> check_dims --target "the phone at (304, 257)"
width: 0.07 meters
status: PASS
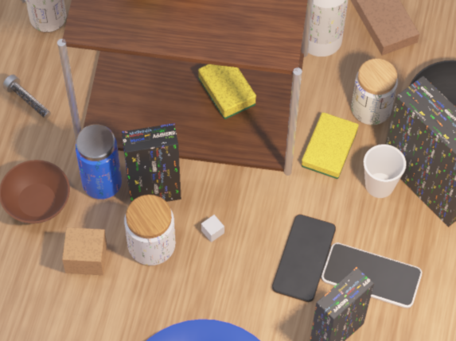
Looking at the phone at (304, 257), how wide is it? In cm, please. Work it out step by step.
True size ~ 7.0 cm, as given
So the width is 7.0 cm.
